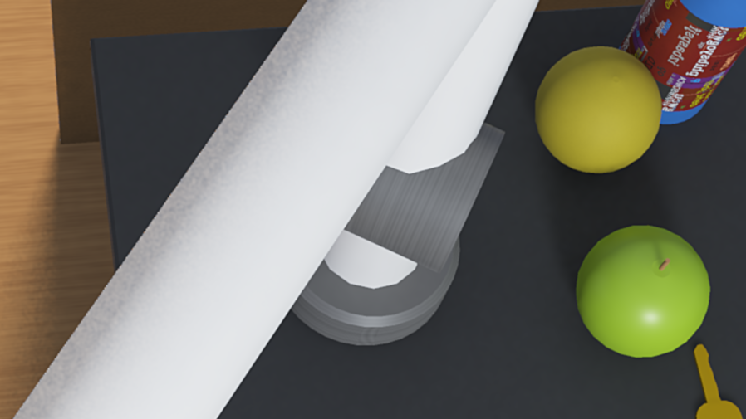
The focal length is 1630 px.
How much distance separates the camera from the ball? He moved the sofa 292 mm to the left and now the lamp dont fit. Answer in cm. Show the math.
True size ≈ 6.5 cm
Endpoints: (535, 109), (661, 109)
Apparent size = 661 - 535 = 126 px
Distance from the camera = focal length * true size / apparent size = 1630 * 6.5 / 126 = 84.1 cm
